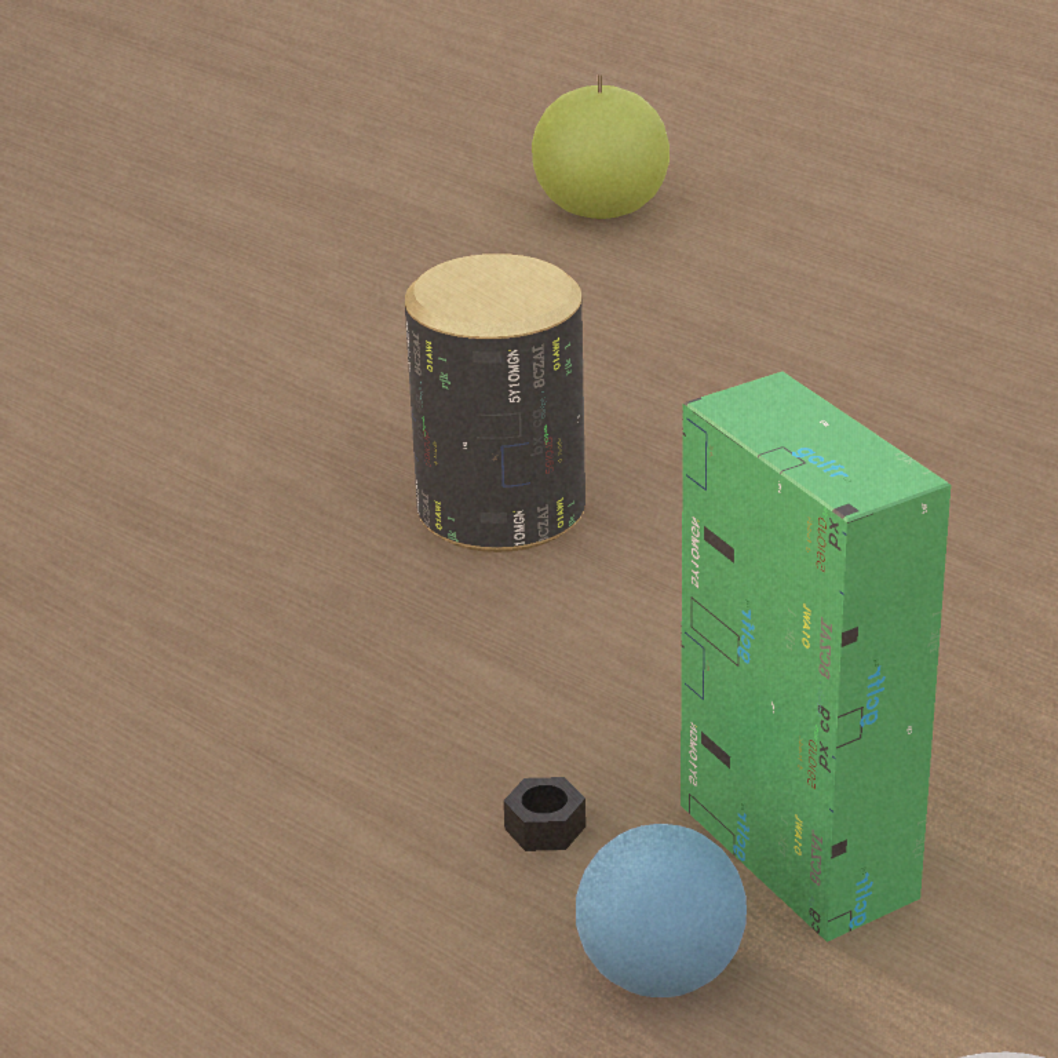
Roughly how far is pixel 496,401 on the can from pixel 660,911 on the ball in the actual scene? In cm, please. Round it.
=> Roughly 29 cm.
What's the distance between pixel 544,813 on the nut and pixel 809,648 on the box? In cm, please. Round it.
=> Roughly 16 cm.
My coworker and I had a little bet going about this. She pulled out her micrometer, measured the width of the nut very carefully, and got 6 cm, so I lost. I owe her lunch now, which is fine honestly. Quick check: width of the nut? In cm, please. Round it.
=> 6 cm.
